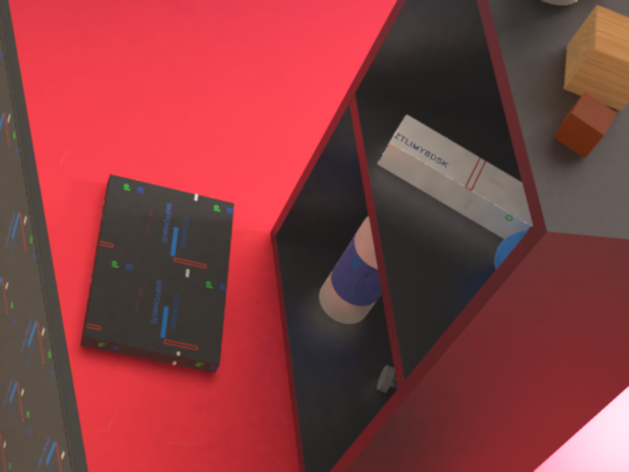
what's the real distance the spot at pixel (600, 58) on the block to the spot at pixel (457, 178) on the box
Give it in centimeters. 28.2 cm.
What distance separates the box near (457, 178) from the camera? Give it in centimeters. 125.8 cm.
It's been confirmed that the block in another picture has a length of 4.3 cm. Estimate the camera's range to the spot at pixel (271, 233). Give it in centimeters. 154.3 cm.
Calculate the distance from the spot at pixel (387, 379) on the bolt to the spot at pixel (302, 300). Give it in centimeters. 13.5 cm.
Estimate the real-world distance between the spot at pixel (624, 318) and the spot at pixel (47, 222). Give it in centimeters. 67.3 cm.
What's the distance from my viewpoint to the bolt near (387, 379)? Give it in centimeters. 143.8 cm.
